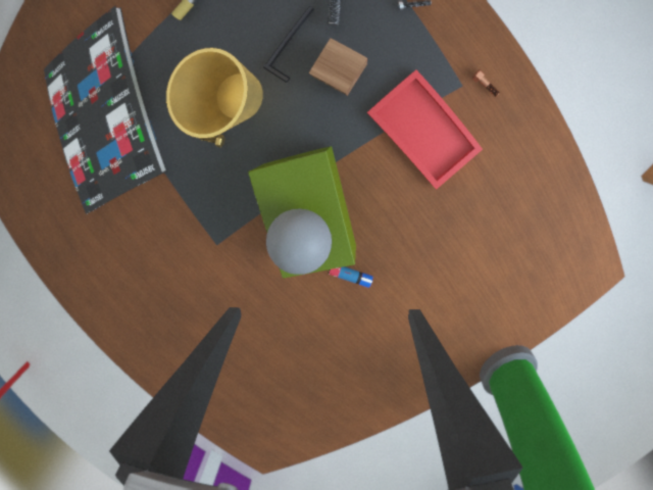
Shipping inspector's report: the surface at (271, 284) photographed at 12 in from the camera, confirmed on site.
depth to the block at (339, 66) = 8 in
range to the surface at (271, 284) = 12 in
